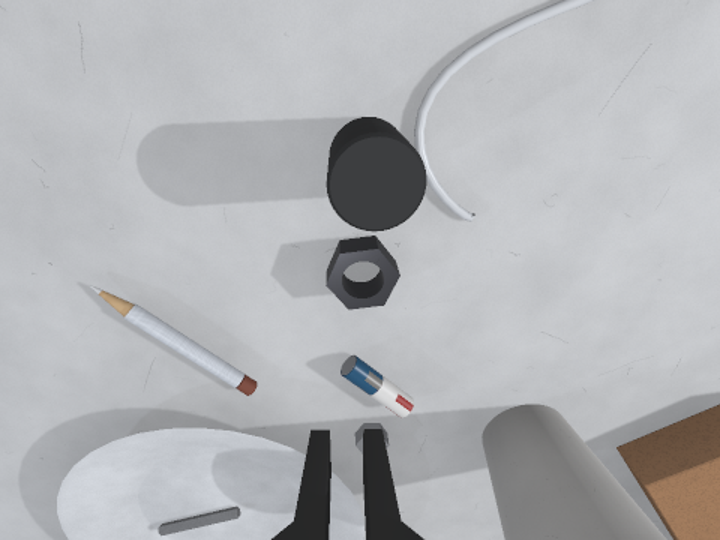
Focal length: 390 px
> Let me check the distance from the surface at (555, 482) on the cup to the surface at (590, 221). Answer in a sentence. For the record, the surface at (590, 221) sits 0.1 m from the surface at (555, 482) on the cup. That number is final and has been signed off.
Between the surface at (555, 482) on the cup and the surface at (590, 221), the distance is 0.1 m.
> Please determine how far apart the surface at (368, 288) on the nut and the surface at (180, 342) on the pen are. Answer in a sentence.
From the surface at (368, 288) on the nut to the surface at (180, 342) on the pen it is 0.081 m.
